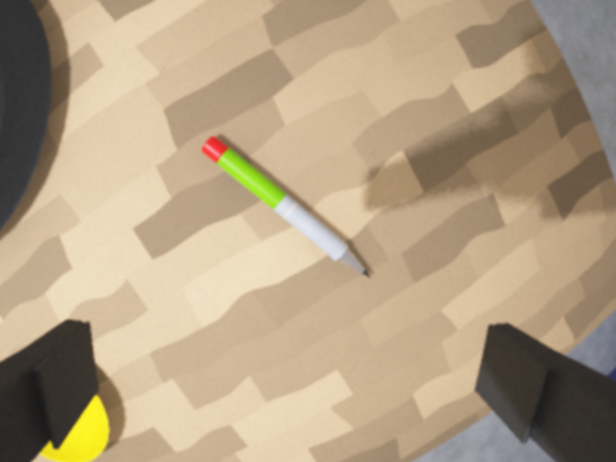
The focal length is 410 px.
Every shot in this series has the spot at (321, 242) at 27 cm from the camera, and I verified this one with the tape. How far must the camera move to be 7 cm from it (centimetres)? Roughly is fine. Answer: 20
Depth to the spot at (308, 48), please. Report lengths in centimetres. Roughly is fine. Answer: 27
